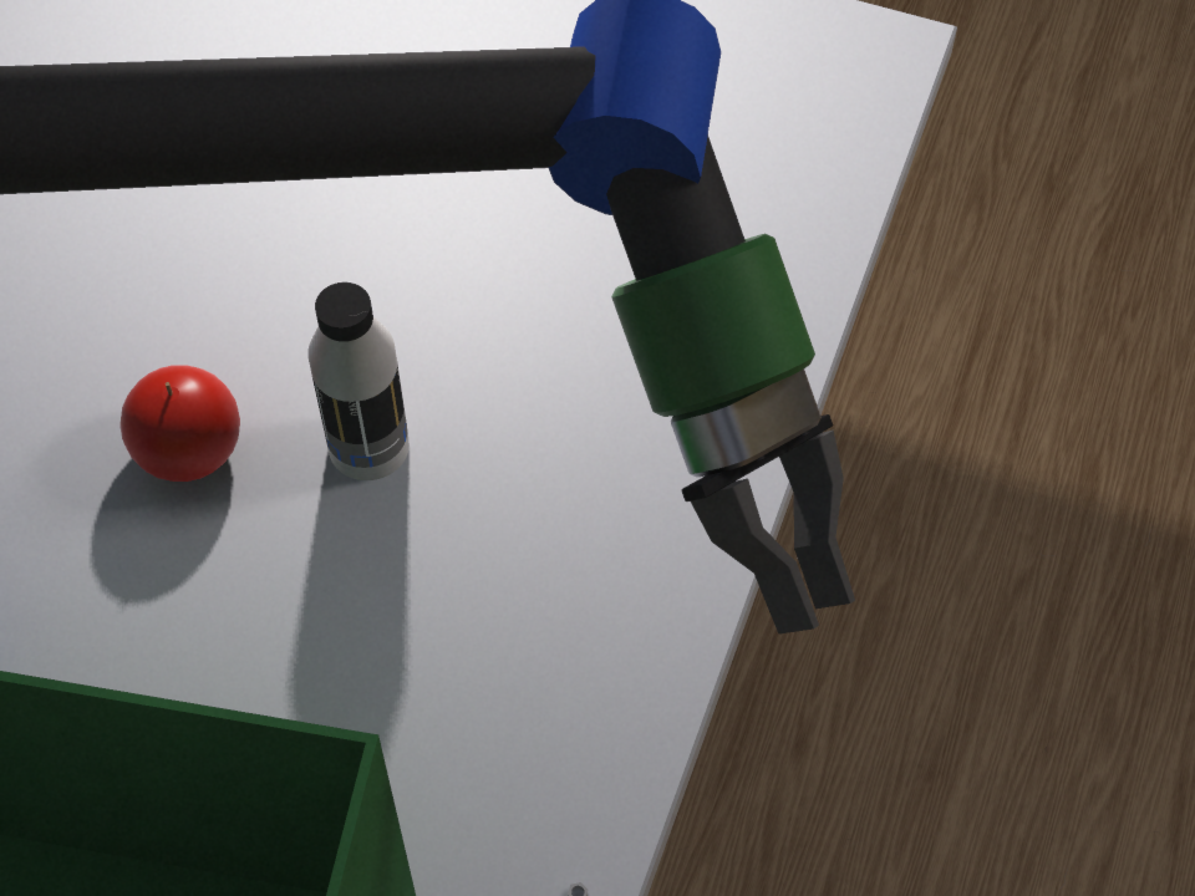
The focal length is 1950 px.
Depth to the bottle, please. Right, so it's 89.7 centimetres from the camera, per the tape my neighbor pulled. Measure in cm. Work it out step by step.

Depth = 89.7 cm, as given
Answer: 89.7 cm
